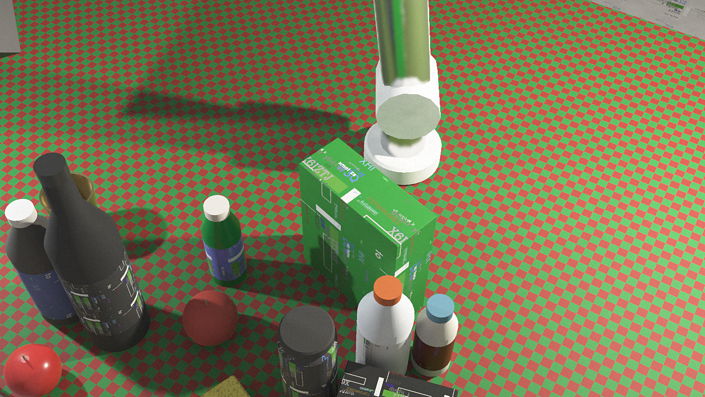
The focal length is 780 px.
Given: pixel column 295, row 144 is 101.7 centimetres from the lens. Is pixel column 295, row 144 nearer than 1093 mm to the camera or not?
Yes.
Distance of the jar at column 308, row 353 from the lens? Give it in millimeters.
Roughly 693 mm.
